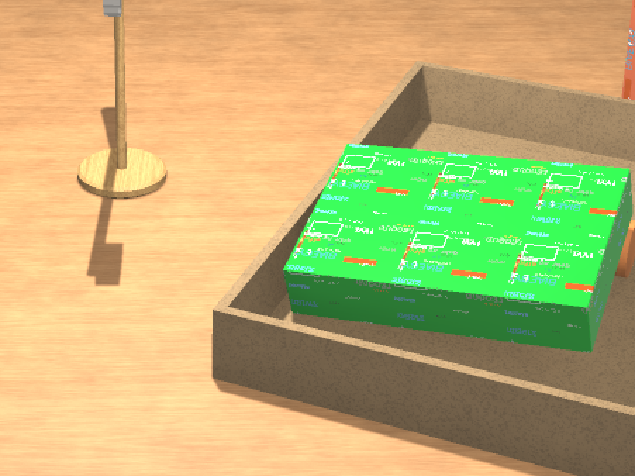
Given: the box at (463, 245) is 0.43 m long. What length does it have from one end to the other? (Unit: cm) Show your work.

Actual span ≈ 43.0 cm (as stated)
Answer: 43.0 cm
